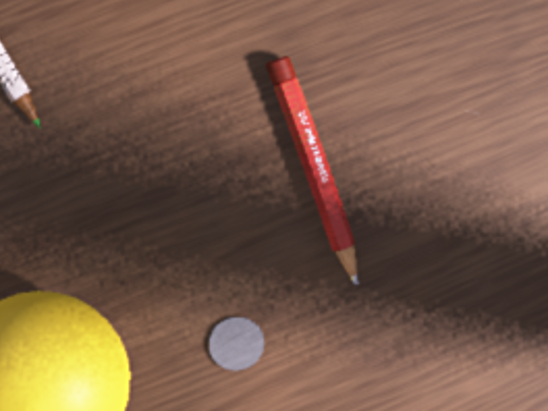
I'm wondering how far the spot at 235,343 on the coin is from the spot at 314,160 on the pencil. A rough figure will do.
~0.08 m

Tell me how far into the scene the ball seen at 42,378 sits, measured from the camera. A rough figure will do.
~0.27 m

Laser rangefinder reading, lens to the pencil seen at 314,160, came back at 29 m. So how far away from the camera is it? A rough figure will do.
I think there's been a mix-up: it looks like 0.33 m, not 29 m.

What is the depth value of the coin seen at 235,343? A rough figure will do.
~0.34 m

